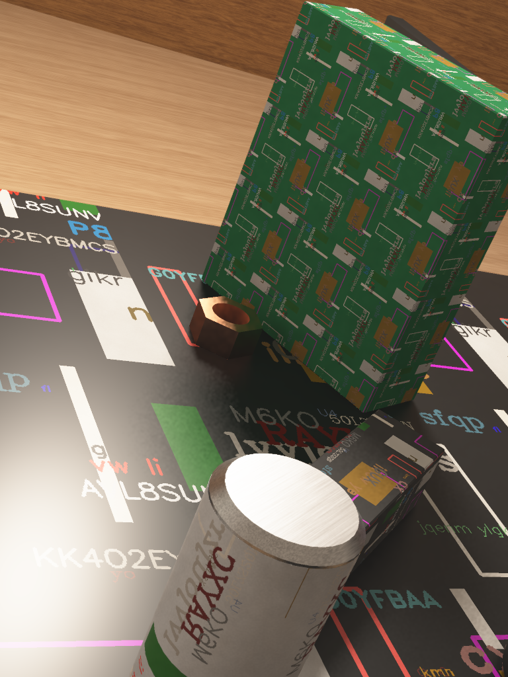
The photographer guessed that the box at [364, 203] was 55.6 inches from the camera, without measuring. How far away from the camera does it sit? 27.2 inches
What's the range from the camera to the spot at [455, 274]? 27 inches
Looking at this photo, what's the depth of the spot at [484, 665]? 21.3 inches
